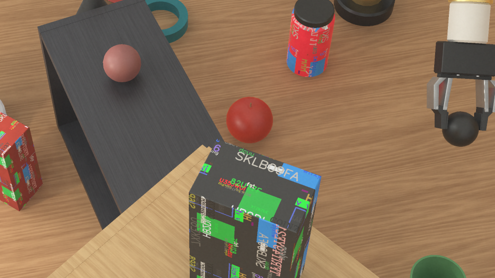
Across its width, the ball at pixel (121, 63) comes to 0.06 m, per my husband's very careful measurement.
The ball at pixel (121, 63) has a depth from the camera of 1.48 m.
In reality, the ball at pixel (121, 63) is 0.06 m wide.
